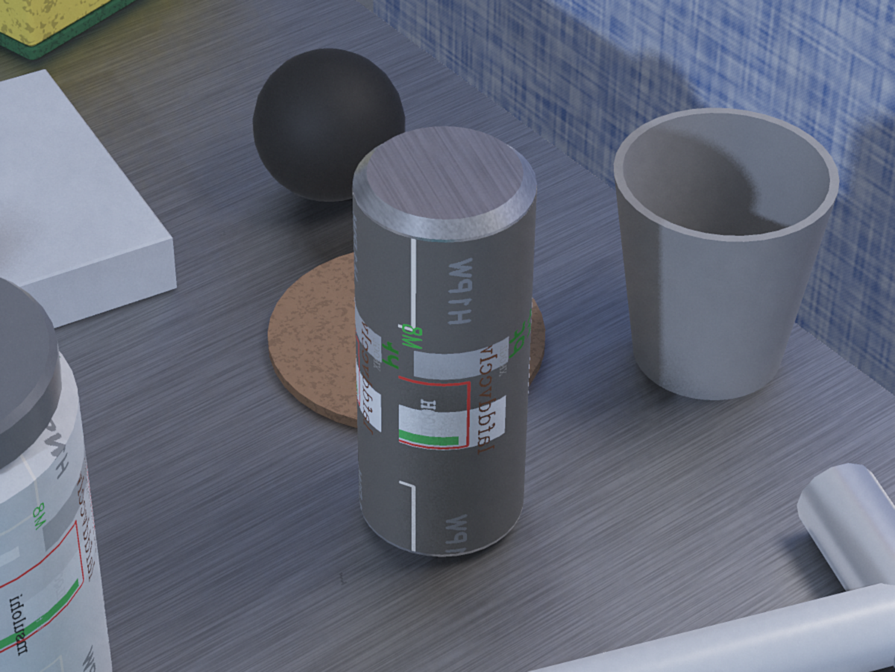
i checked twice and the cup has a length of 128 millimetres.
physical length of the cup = 128 millimetres
